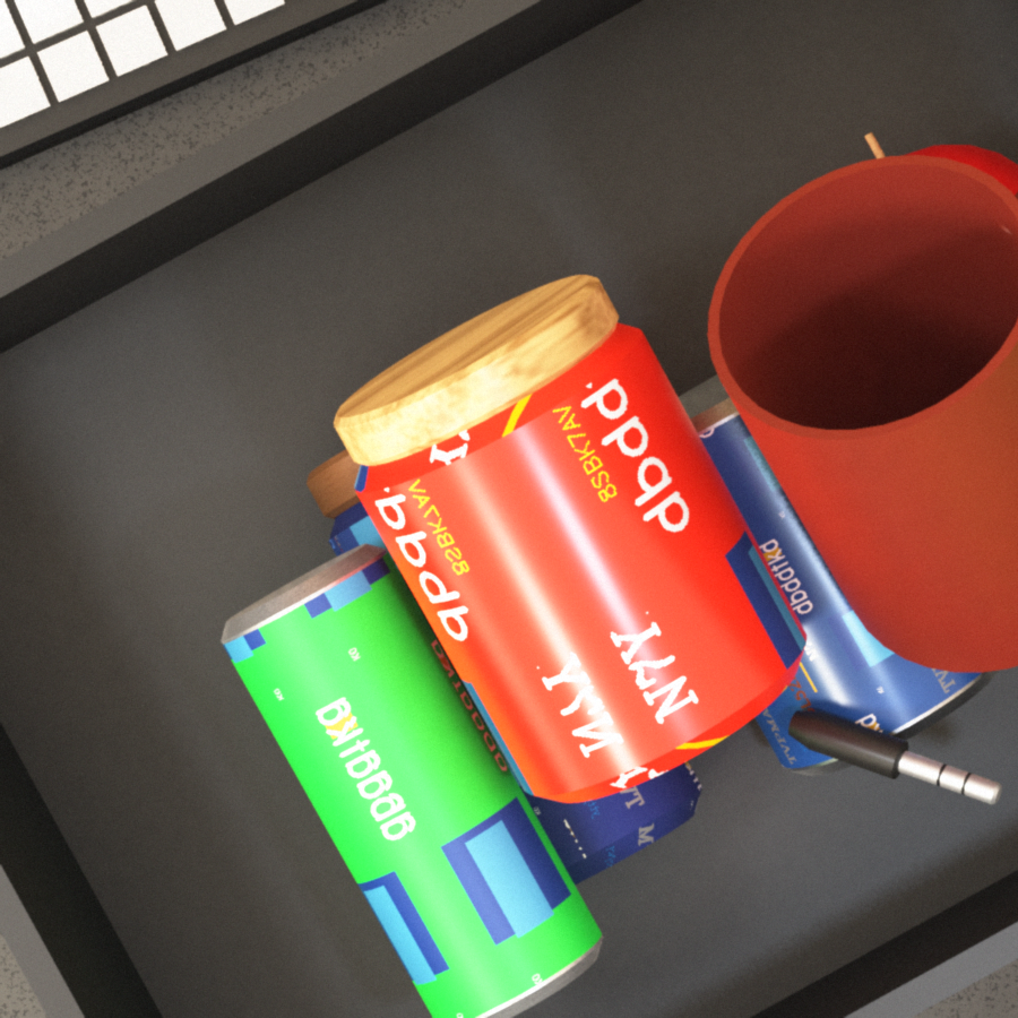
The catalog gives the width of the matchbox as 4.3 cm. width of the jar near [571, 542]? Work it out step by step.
Distance from the camera ≈ 115.1 cm
Endpoints: (429, 621), (714, 466)
Size in pixels = √((714 - 429)² + (621 - 466)²) = 324 px
Focal length ≈ 4260 px
Real size = distance from the camera × size in pixels / focal length = 115.1 × 324 / 4260 = 8.8 cm
